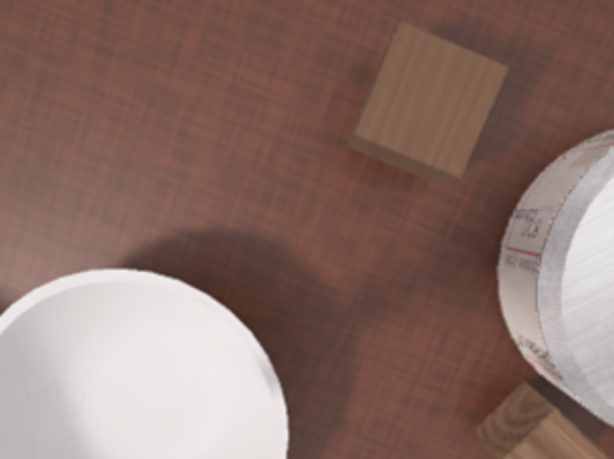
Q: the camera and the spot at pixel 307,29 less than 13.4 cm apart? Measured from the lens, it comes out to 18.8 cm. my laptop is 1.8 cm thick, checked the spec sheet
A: No
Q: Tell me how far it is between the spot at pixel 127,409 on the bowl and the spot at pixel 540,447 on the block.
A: 14.9 cm
